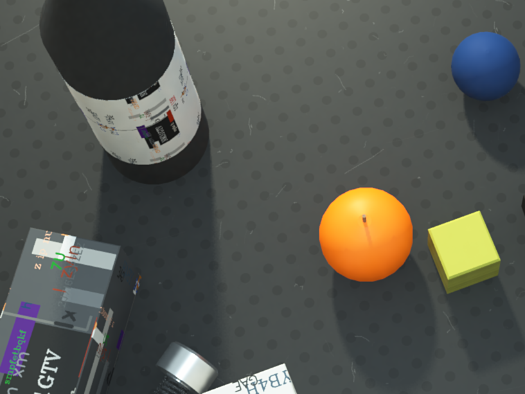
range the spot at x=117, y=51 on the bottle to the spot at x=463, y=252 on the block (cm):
27.2
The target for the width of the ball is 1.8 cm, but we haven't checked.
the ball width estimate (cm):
4.9
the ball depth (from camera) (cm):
97.6
